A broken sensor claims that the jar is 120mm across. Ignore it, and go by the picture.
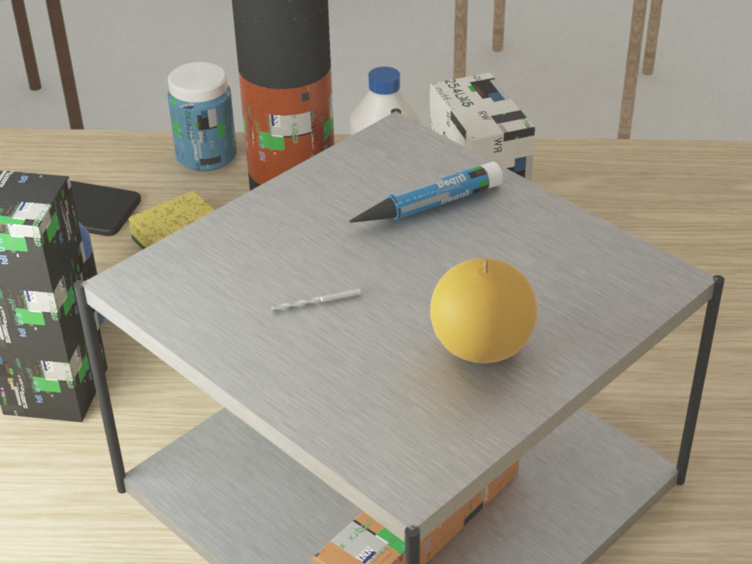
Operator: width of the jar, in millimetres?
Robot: 63
